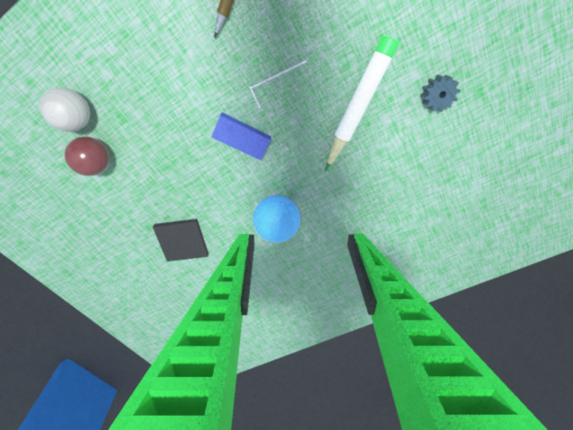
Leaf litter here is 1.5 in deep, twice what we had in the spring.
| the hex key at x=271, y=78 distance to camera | 12.8 in |
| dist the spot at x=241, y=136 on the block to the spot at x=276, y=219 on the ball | 3.8 in |
